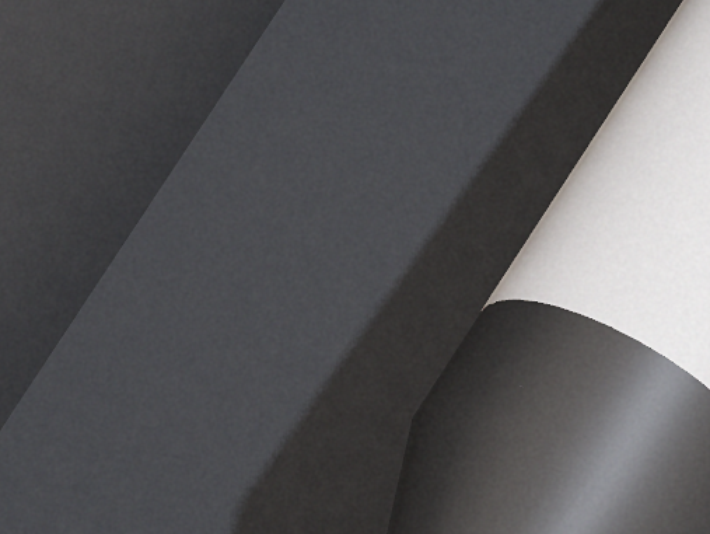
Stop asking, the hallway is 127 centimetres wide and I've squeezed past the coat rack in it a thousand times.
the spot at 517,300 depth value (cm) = 36
